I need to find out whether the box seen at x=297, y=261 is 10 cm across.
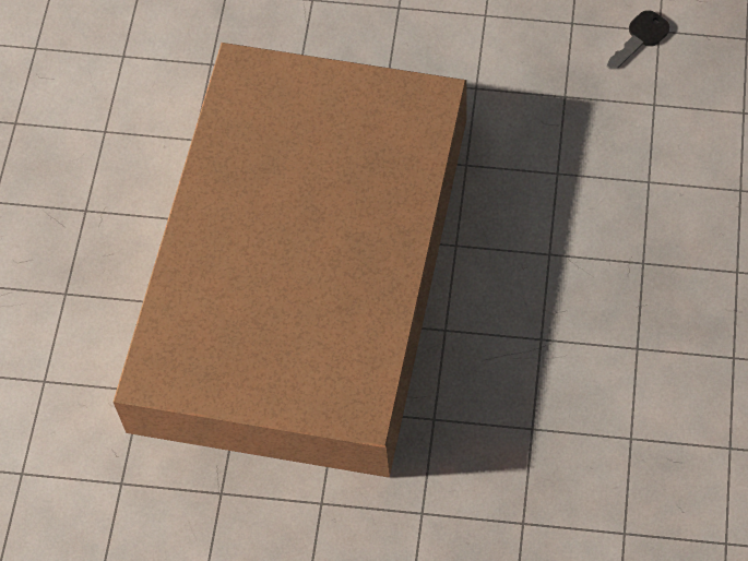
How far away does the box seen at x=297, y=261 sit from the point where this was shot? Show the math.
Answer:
True size ≈ 13.9 cm
Endpoints: (165, 228), (430, 285)
Size in the image = √((430 − 165)² + (285 − 228)²) = 271 px
Focal length ≈ 1860 px
Distance = focal length × true size / size in the image = 1860 × 13.9 / 271 = 95.4 cm
